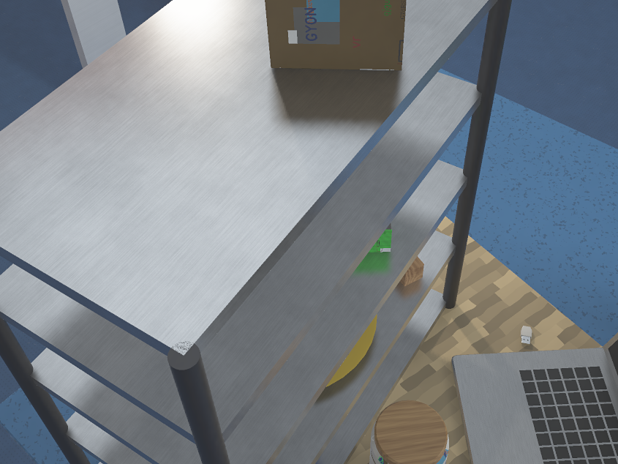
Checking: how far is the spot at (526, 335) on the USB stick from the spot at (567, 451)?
~7.1 in
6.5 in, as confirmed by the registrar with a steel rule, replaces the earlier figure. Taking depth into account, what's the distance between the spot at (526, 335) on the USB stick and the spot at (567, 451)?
6.5 in
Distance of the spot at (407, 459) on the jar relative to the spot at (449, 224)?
~18.5 in
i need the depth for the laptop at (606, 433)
~35.9 in
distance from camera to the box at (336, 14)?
~22.3 in
